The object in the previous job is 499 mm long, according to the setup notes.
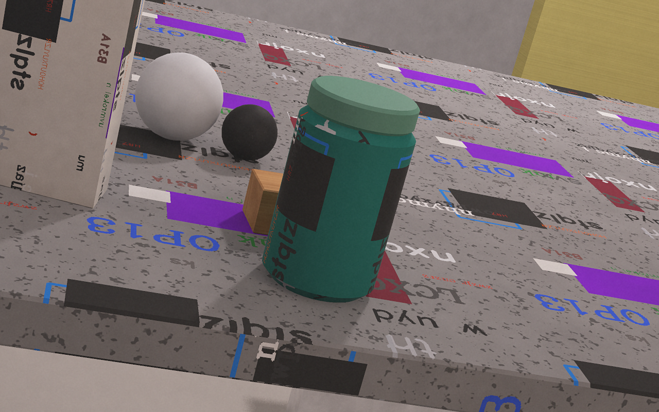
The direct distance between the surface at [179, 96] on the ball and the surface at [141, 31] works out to 395 mm.
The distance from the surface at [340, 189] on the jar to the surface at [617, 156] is 660 mm.
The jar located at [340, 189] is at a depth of 621 mm.
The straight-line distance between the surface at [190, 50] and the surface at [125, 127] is 321 mm.
